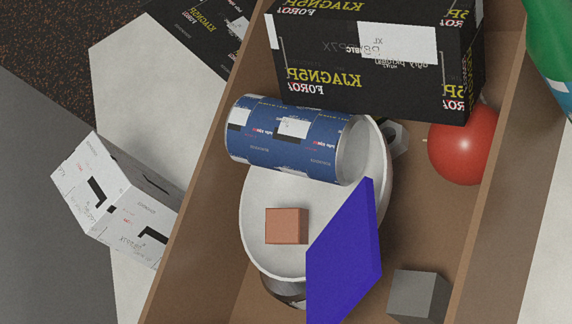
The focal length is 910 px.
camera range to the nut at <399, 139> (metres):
0.889
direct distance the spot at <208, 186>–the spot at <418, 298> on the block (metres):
0.234
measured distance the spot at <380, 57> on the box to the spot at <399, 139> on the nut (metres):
0.156
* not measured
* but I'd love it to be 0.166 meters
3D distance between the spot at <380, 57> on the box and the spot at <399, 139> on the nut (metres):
0.156
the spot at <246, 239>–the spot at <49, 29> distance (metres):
2.339
